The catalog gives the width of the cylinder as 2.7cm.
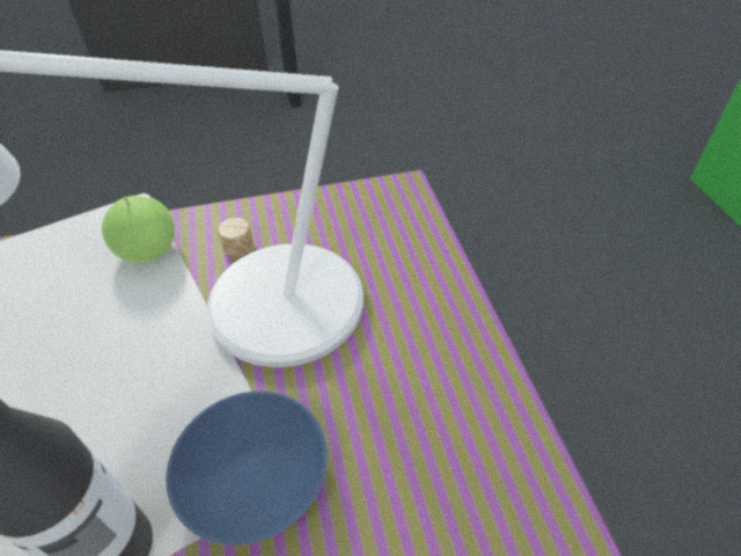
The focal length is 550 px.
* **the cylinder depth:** 49.9cm
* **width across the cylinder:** 2.7cm
